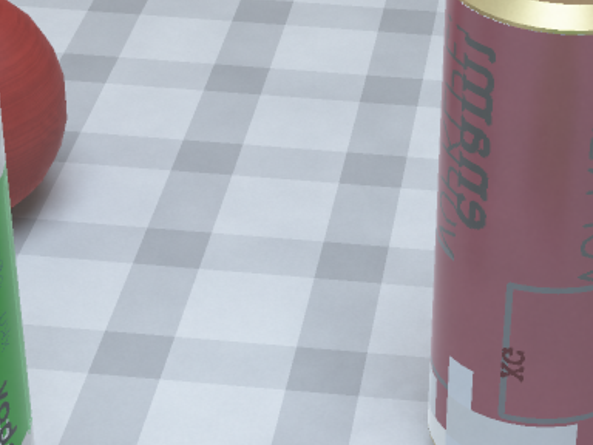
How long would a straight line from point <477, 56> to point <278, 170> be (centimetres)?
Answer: 19.8 centimetres
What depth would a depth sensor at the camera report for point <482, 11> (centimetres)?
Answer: 39.6 centimetres
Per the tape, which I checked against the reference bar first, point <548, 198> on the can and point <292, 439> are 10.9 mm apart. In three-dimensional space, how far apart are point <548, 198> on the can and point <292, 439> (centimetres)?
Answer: That 10.9 mm doesn't fit this picture. I'd estimate 10.9 centimetres.
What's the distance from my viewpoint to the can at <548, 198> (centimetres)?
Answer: 41.1 centimetres
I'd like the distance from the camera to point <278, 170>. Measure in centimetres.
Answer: 59.4 centimetres
